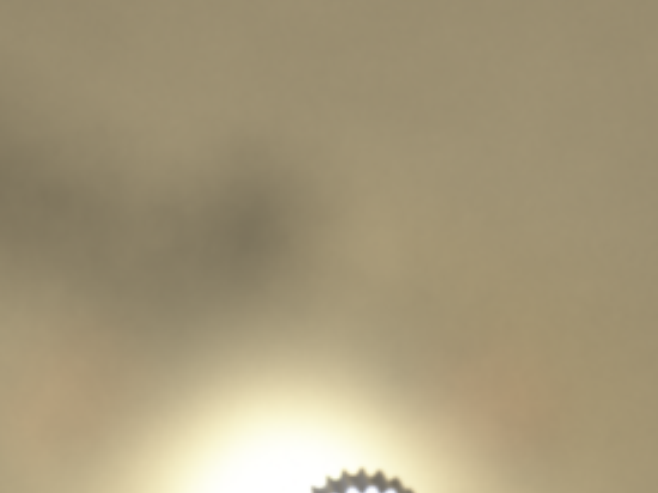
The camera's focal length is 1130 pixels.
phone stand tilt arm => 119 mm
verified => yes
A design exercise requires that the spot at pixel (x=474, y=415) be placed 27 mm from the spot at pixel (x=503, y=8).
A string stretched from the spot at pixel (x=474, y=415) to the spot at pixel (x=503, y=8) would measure 57 mm.
